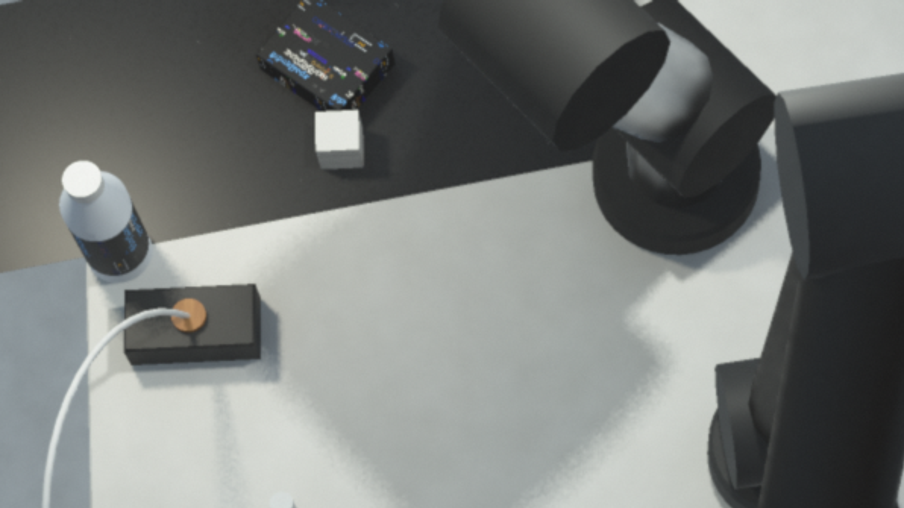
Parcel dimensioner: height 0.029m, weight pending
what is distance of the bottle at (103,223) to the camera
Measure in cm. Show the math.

True size ≈ 5.1 cm
Edges: (73, 236), (132, 206)
Apparent size = √((132 - 73)² + (236 - 206)²) = 66 px
Focal length ≈ 2470 px
Depth = focal length · true size / apparent size = 2470 · 5.1 / 66 = 190.9 cm
